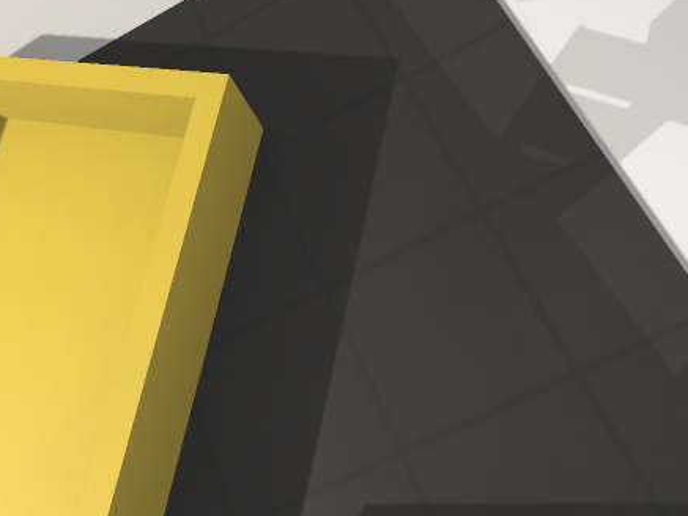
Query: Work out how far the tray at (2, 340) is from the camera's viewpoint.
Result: 166mm
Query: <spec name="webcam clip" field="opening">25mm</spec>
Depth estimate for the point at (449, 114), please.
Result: 164mm
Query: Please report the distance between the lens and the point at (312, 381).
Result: 151mm
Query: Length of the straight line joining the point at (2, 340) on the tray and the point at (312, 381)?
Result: 90mm
